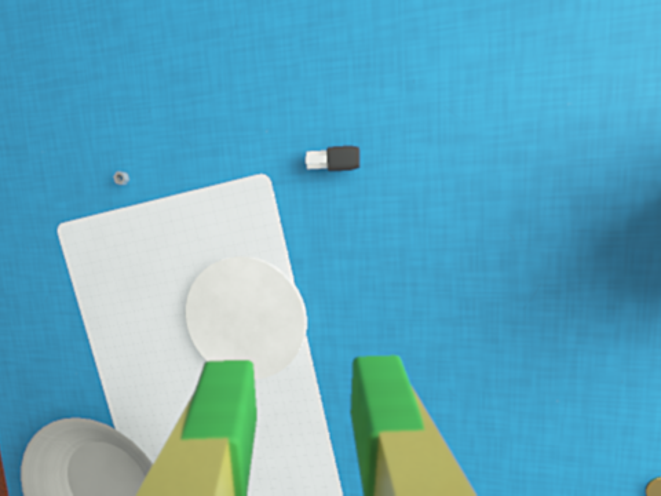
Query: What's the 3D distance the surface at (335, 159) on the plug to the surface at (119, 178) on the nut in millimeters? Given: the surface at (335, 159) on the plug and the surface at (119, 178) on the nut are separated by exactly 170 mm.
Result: 170 mm
